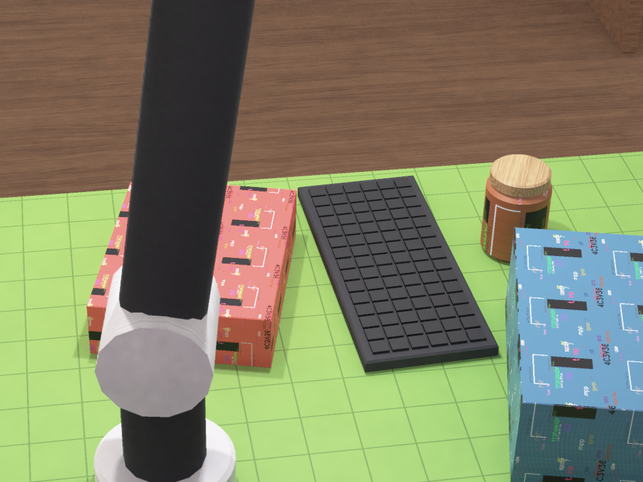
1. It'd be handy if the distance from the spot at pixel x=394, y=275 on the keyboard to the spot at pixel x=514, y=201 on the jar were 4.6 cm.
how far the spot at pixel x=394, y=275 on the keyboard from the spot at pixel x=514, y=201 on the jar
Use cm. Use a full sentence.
The Euclidean distance from the spot at pixel x=394, y=275 on the keyboard to the spot at pixel x=514, y=201 on the jar measures 14 cm.
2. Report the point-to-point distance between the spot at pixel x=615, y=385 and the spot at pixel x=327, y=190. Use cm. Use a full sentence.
A string stretched from the spot at pixel x=615, y=385 to the spot at pixel x=327, y=190 would measure 47.5 cm.
